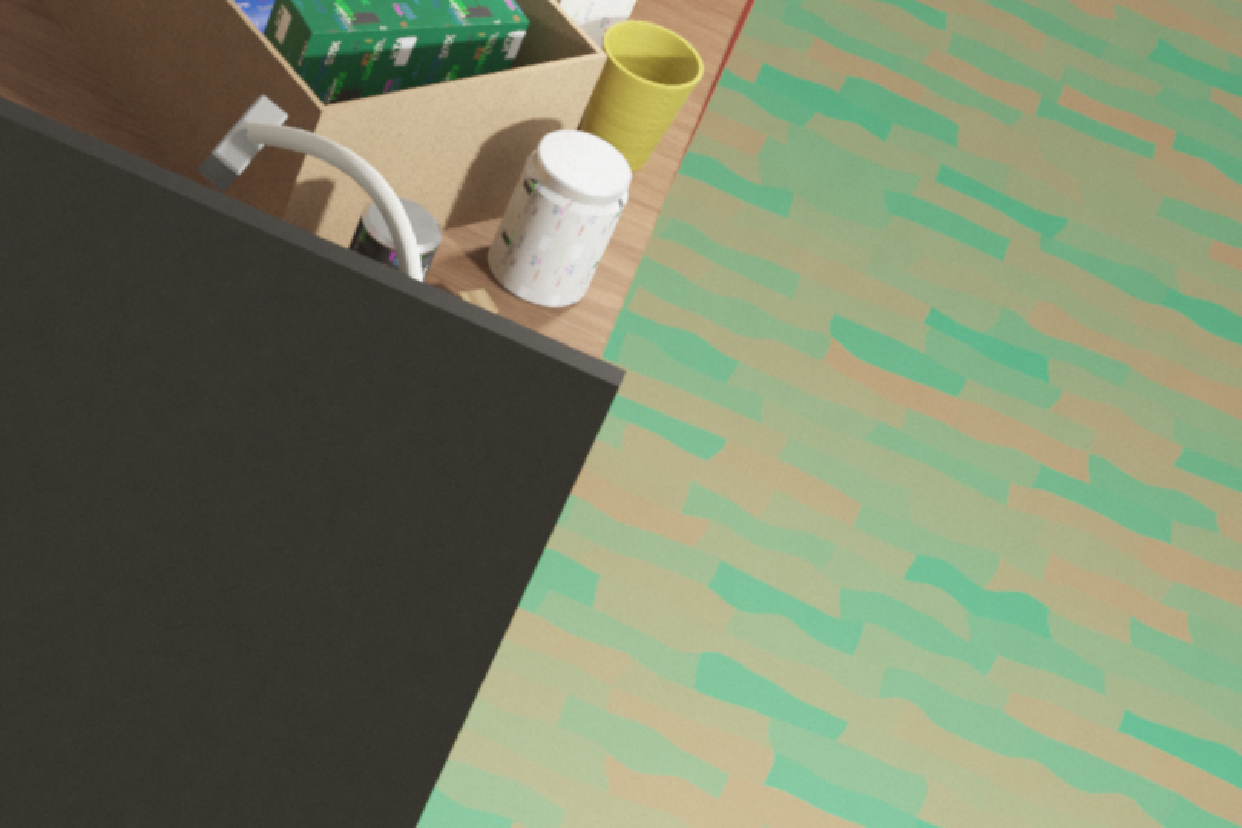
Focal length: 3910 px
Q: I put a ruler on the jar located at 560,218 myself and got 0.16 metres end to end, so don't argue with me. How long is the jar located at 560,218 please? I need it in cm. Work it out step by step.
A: Actual size ≈ 16.0 cm, as given
No estimate is needed, so the answer is 16.0 cm.
